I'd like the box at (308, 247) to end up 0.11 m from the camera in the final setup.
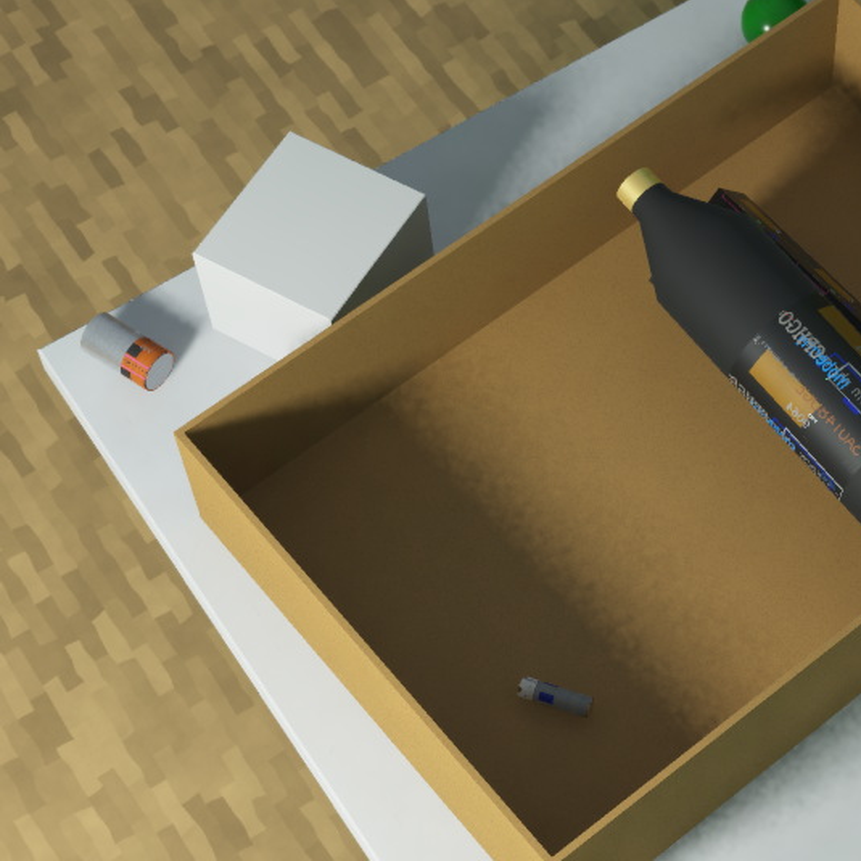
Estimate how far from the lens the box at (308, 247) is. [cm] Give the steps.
Physical size ≈ 16.0 cm
Edge pixels: (243, 341), (377, 172)
Apparent size = √((377 - 243)² + (341 - 172)²) = 216 px
Focal length ≈ 2580 px
Distance from the camera = focal length · physical size / apparent size = 2580 · 16.0 / 216 = 191.1 cm
